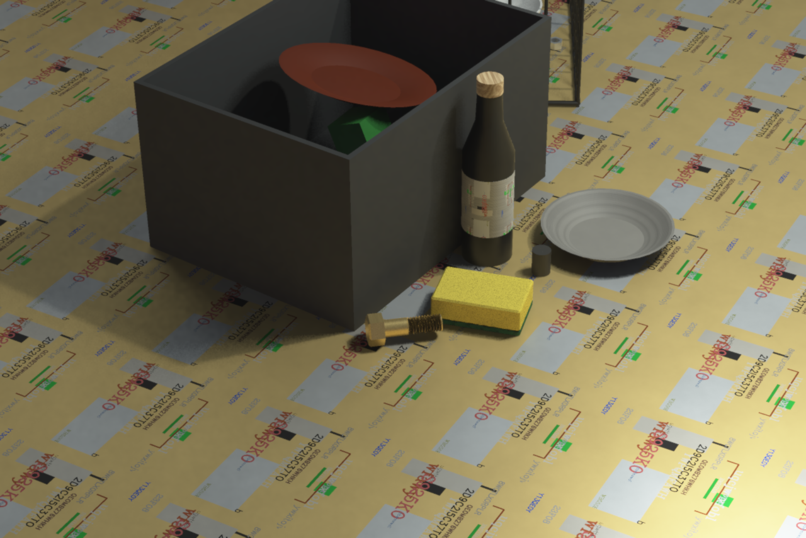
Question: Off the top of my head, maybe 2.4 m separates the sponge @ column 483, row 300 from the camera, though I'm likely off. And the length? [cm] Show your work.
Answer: Depth ~ 206.6 cm
Edges: (433, 293), (530, 308)
Size in the image = sqrt((530 - 433)**2 + (308 - 293)**2) = 98 px
Focal length ~ 1870 px
Actual size = depth * size in the image / focal length = 206.6 * 98 / 1870 = 10.8 cm
